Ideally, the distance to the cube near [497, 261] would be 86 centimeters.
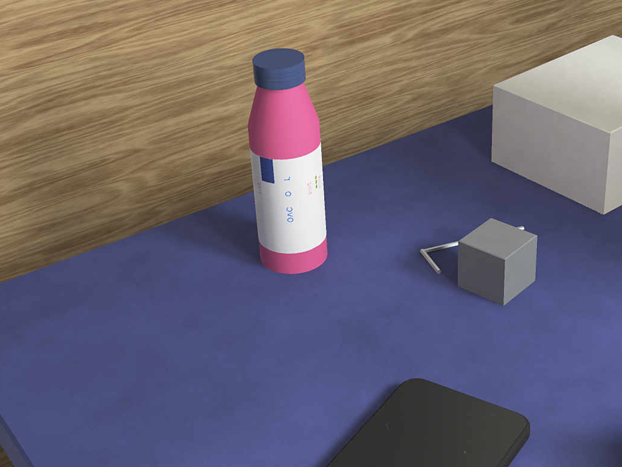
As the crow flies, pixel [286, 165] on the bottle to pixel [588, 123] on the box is 20 centimeters.
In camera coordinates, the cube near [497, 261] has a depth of 66.1 centimeters.
